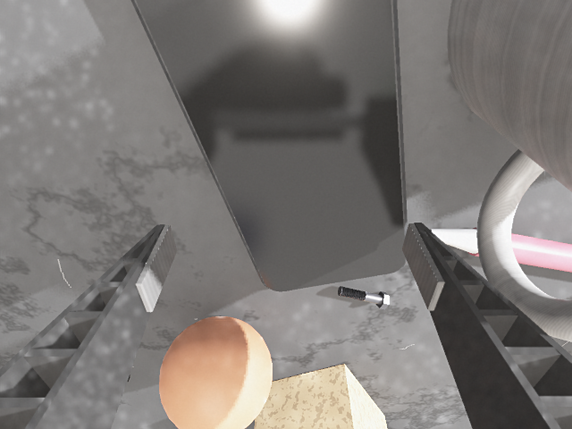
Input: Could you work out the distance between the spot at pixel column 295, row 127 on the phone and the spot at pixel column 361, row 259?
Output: approximately 69 mm
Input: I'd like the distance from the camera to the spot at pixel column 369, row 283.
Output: approximately 170 mm
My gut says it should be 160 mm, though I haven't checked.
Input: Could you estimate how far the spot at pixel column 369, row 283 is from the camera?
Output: approximately 170 mm
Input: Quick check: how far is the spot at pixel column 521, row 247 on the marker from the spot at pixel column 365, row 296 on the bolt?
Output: approximately 71 mm
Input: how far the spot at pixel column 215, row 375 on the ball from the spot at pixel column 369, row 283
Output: approximately 86 mm
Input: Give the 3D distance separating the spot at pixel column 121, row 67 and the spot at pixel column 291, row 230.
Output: approximately 83 mm
